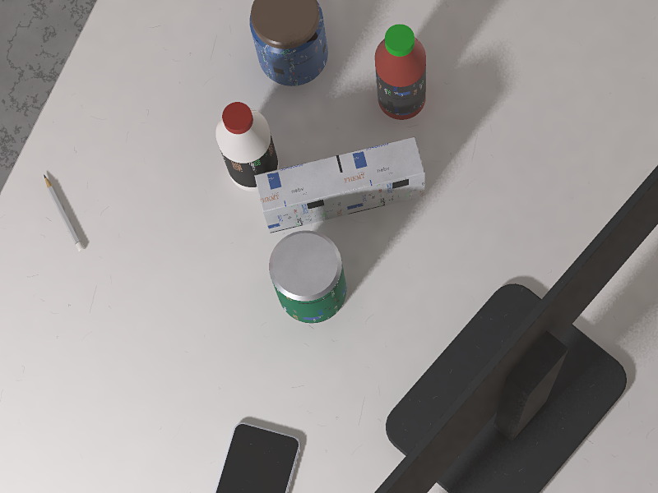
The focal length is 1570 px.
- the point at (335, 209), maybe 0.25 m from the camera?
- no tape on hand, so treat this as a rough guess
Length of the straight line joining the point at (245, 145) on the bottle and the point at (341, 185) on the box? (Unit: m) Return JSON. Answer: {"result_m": 0.11}
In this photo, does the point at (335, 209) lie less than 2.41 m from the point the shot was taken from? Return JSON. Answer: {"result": true}
